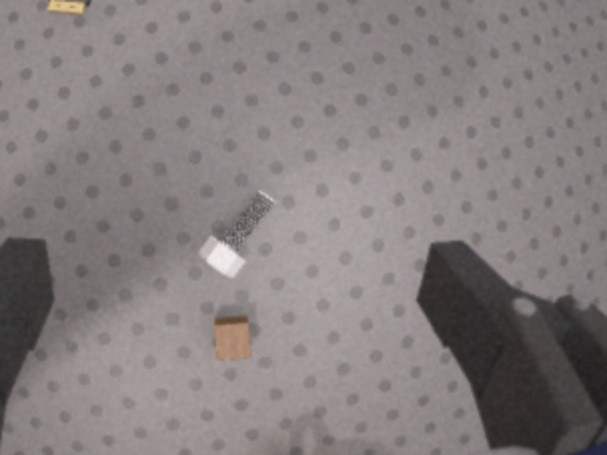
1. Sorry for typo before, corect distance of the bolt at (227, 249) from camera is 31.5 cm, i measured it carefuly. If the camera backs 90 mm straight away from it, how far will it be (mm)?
405 mm
